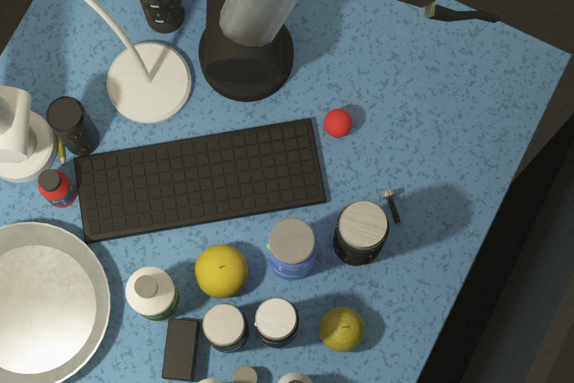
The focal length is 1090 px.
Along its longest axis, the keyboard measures 0.36 meters.
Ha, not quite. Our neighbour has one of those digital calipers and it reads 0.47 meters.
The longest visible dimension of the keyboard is 0.47 meters.
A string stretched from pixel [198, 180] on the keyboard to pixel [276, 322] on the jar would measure 0.37 meters.
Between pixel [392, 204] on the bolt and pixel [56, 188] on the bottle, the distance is 0.64 meters.
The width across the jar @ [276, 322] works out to 0.08 meters.
